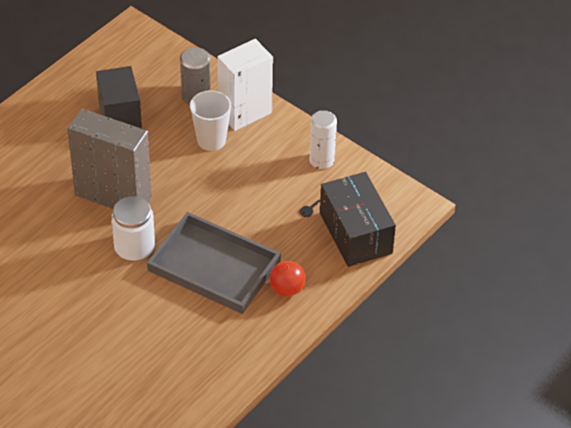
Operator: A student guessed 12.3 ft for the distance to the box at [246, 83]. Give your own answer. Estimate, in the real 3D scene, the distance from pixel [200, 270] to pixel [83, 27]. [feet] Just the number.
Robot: 6.5
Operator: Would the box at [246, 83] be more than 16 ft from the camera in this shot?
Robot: no
